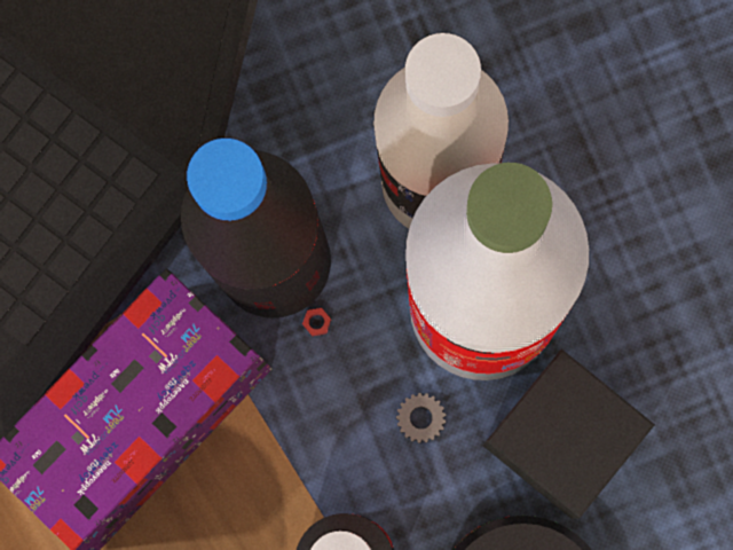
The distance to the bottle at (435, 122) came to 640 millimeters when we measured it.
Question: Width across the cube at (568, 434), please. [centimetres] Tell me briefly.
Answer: 4.9 centimeters wide.

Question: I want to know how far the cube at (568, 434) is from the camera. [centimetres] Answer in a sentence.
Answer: The camera is 74.7 centimeters from the cube at (568, 434).

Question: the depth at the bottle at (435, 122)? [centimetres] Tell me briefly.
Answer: Using the given value, 64 centimeters.

